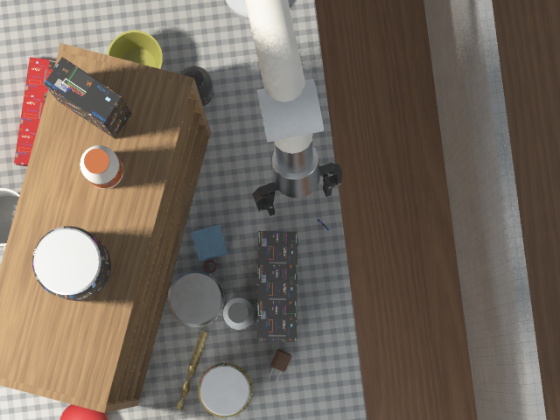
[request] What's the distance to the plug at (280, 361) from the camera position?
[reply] The camera is separated from the plug at (280, 361) by 3.66 m.
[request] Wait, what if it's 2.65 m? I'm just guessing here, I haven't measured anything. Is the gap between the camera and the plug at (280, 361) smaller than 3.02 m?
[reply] no
